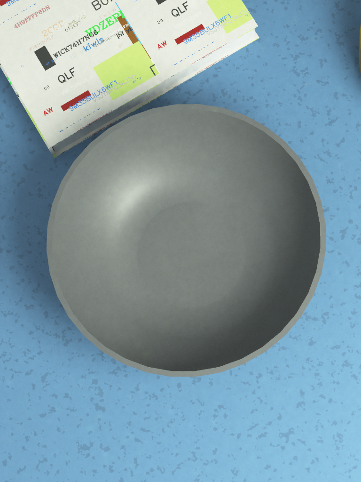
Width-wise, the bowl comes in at 5.8 inches.
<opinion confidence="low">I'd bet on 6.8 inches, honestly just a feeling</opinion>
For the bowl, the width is 5.8 inches.
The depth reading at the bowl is 33.2 inches.
